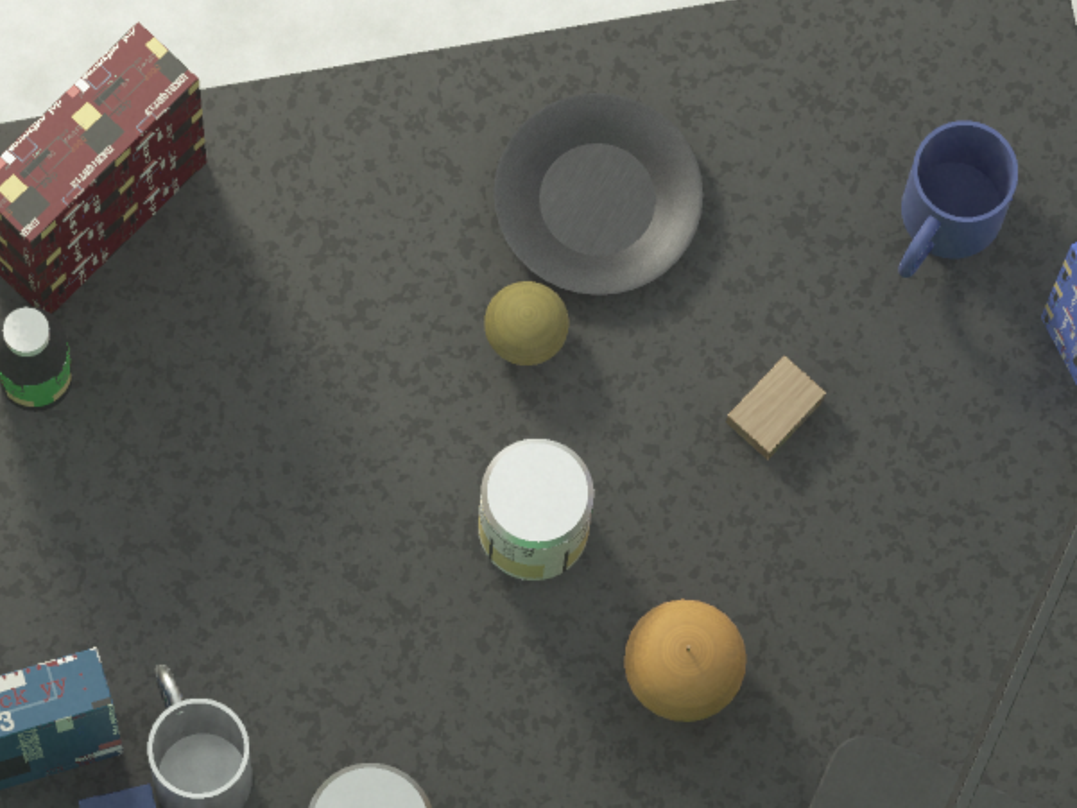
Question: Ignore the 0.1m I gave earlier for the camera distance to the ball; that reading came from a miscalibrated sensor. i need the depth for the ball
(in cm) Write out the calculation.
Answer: True size ≈ 5.5 cm
Edges: (484, 323), (567, 323)
Apparent size = 567 − 484 = 83 px
Focal length ≈ 6340 px
Distance = focal length × true size ÷ apparent size = 6340 × 5.5 ÷ 83 = 420.1 cm
